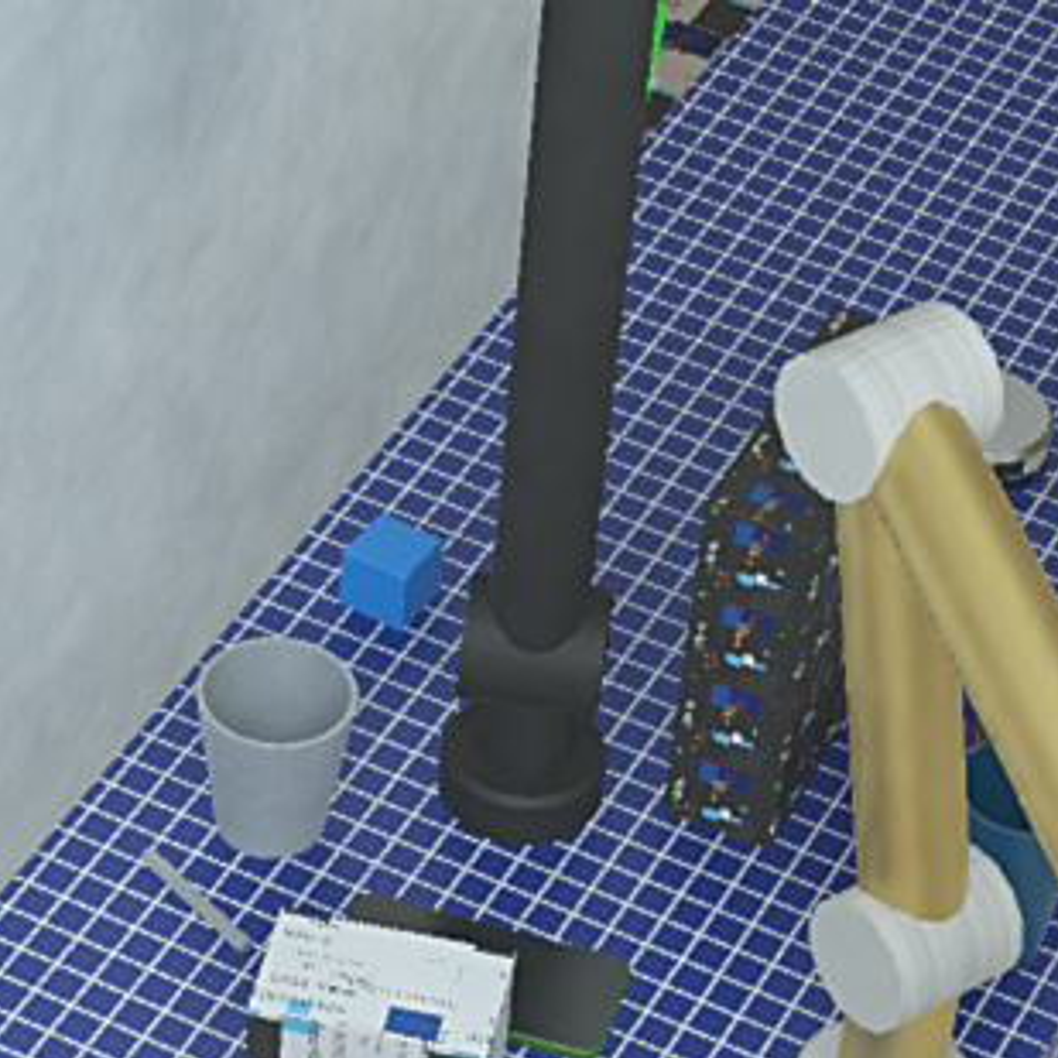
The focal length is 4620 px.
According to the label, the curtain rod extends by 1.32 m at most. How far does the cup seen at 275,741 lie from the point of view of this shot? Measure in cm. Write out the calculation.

True size ≈ 7.3 cm
Edge pixels: (203, 728), (342, 765)
Size in pixels = √((342 − 203)² + (765 − 728)²) = 144 px
Distance = focal length × true size ÷ size in pixels = 4620 × 7.3 ÷ 144 = 234.2 cm
